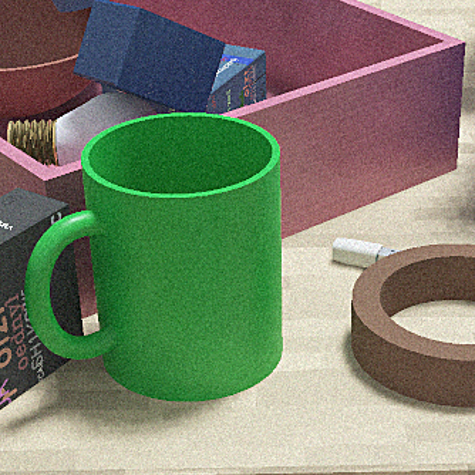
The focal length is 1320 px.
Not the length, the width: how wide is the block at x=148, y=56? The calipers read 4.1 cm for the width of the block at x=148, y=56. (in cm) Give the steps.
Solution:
True size ≈ 4.1 cm, as given
So the width is 4.1 cm.
